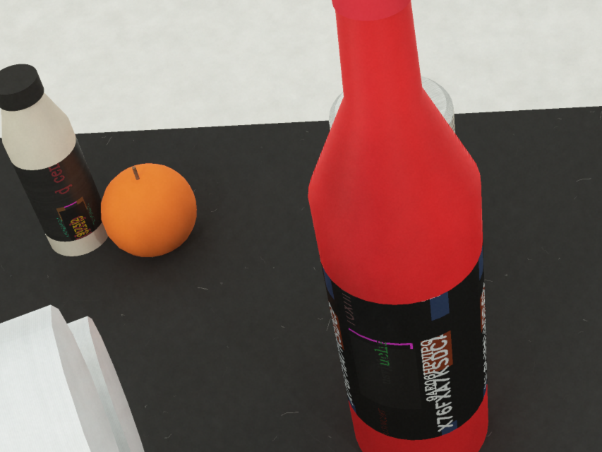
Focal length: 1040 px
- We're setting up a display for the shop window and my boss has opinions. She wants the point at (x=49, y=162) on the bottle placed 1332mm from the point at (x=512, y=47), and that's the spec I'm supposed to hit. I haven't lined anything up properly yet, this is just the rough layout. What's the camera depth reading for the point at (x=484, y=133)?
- 745mm
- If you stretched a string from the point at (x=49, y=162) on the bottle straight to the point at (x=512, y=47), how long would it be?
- 1393mm
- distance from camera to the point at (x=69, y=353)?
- 299mm
